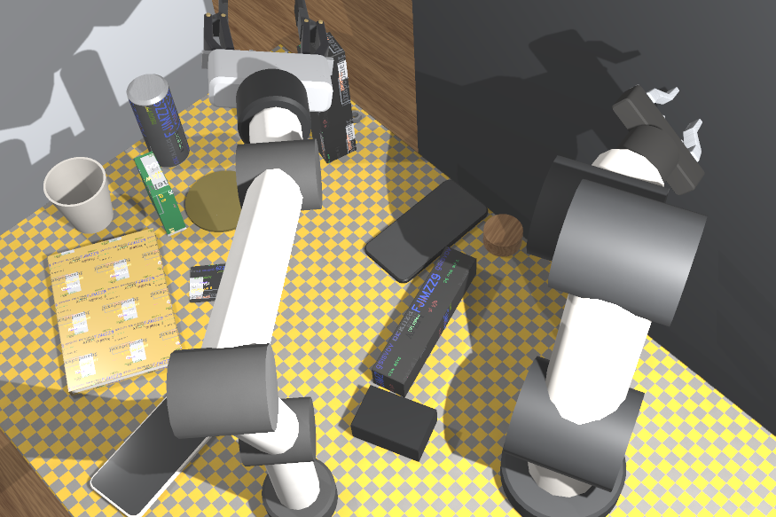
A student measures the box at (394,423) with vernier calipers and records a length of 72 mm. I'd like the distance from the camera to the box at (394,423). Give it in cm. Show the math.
Actual span = 7.2 cm (your figure)
Opposite edges: (358, 409), (430, 436)
Span in the image = √((430 − 358)² + (436 − 409)²) = 77 px
Focal length ≈ 1030 px
Distance from the camera = focal length × actual span / span in the image = 1030 × 7.2 / 77 = 96.3 cm
